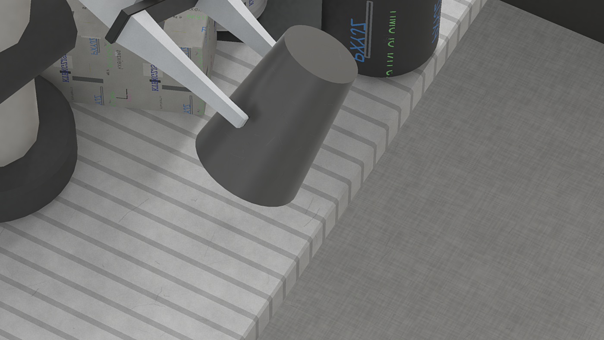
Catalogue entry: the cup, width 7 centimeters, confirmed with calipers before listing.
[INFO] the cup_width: 7 centimeters
